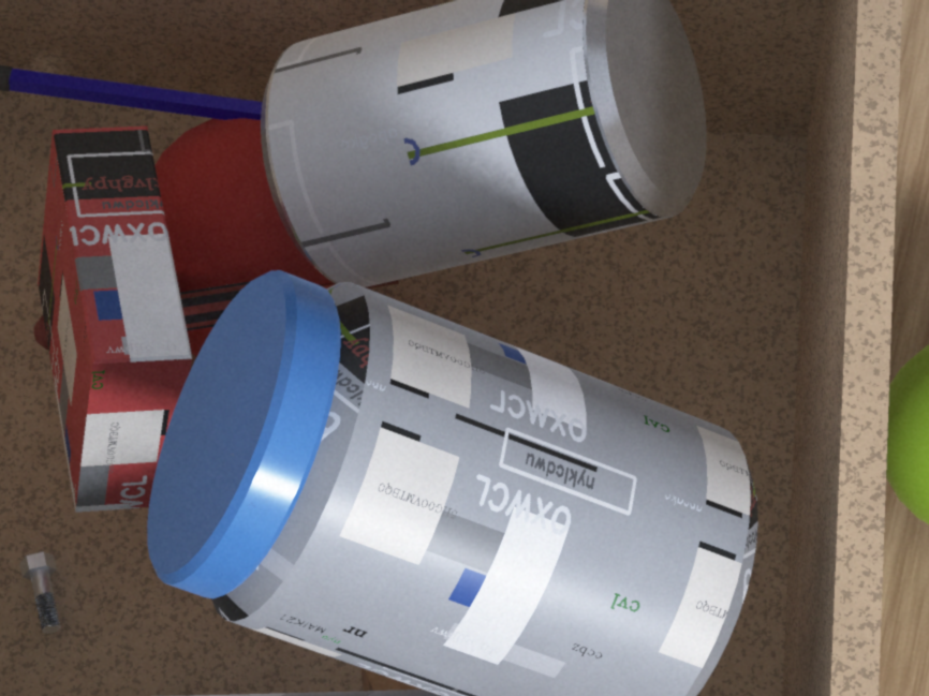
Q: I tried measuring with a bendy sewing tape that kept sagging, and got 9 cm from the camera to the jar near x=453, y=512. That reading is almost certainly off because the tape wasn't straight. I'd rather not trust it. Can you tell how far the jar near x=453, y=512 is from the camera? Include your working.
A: Physical size ≈ 8.8 cm
Opposite edges: (392, 677), (520, 349)
Apparent size = √((520 - 392)² + (677 - 349)²) = 352 px
Focal length ≈ 3740 px
Distance from the camera = focal length · physical size / apparent size = 3740 · 8.8 / 352 = 93.5 cm
